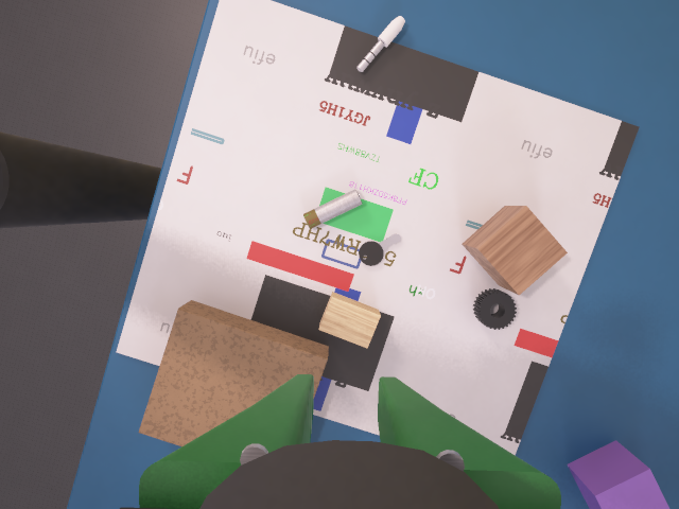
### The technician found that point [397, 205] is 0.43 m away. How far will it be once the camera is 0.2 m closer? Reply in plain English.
It works out to 0.23 m.

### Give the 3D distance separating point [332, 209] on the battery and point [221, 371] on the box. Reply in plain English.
Straight line: 0.163 m.

